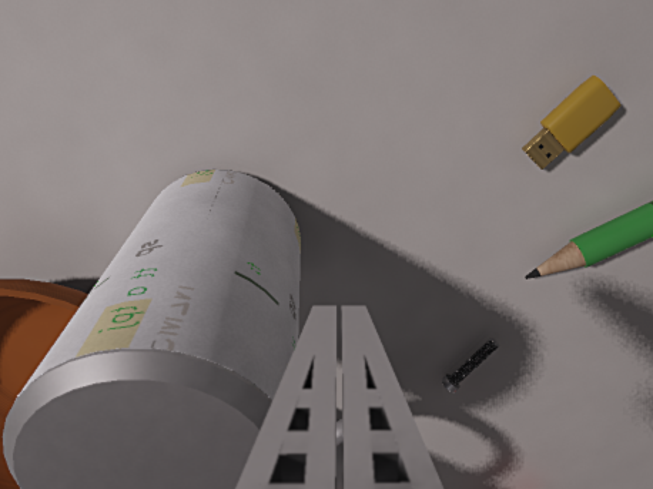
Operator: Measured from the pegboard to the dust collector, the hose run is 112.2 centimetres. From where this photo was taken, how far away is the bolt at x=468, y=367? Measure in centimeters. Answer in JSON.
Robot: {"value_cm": 25.7}
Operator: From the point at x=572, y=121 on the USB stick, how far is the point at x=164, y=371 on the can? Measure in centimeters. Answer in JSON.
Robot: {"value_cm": 17.6}
